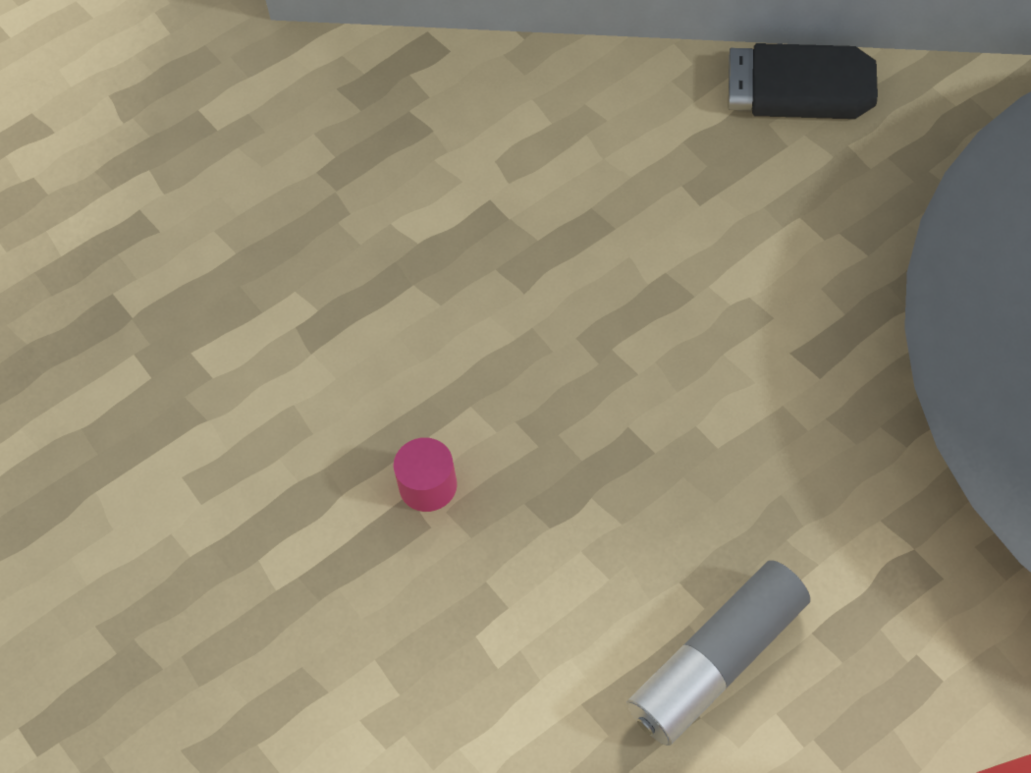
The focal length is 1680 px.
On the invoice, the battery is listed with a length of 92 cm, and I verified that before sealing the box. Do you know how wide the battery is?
approx. 1.4 cm
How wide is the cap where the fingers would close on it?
approx. 1.5 cm
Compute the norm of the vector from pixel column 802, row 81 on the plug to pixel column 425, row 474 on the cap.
approx. 16.6 cm
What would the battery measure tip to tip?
I think there's been a mix-up: it looks like 5.2 cm, not 92 cm.
